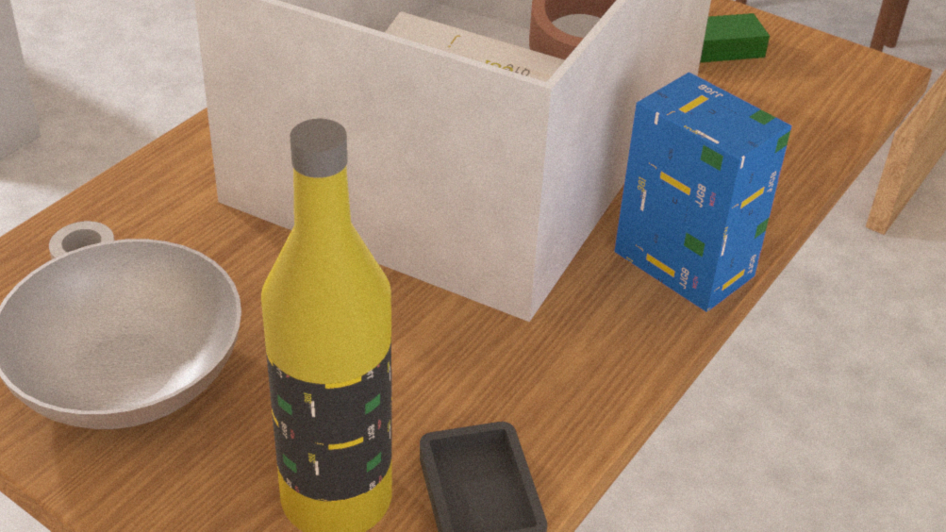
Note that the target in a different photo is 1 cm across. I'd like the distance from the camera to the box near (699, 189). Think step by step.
Actual span ~ 11.5 cm
Endpoints: (625, 174), (771, 210)
Span in the image = sqrt((771 - 625)**2 + (210 - 174)**2) = 150 px
Focal length ~ 1230 px
Depth = focal length * actual span / span in the image = 1230 * 11.5 / 150 = 94.3 cm
